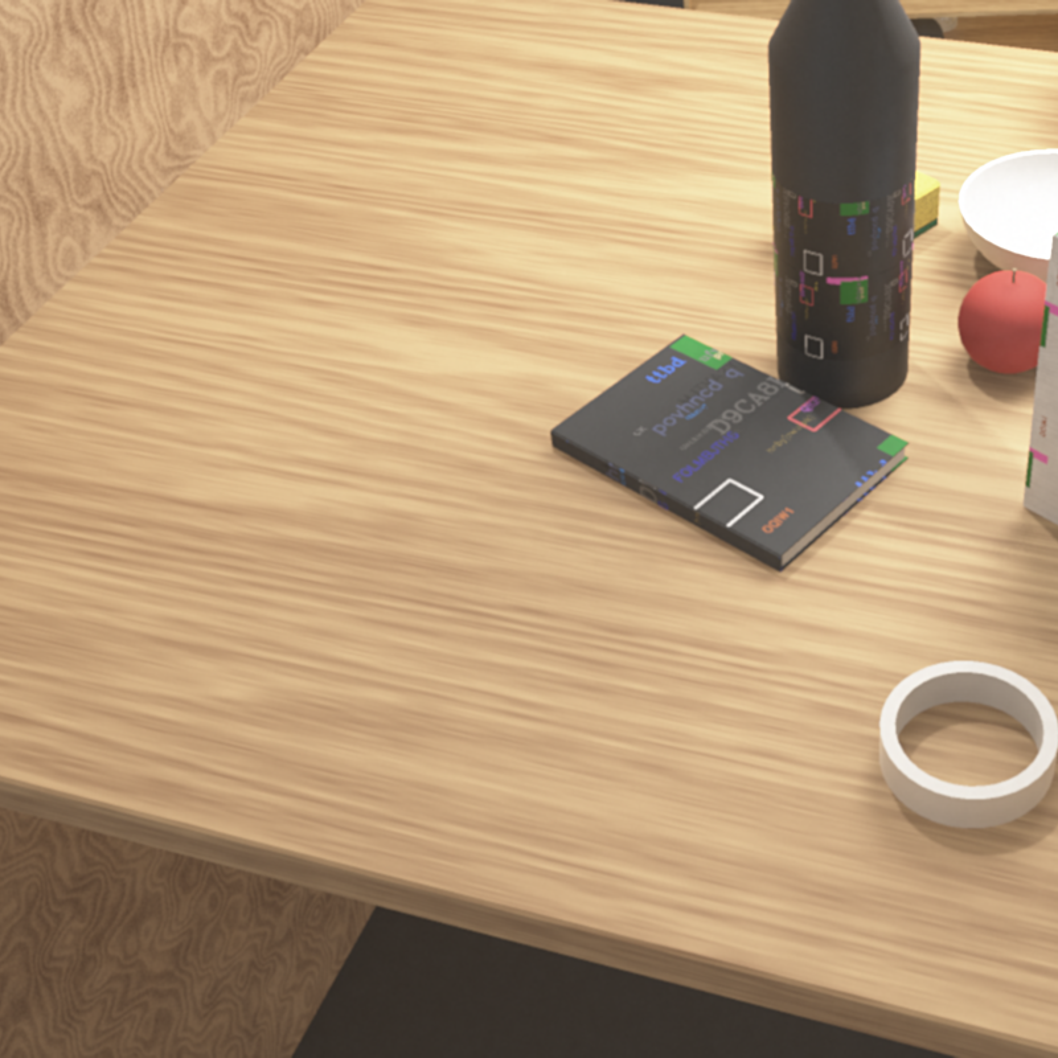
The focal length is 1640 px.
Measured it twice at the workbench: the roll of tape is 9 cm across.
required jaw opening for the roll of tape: 9 cm.
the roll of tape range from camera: 80.9 cm.
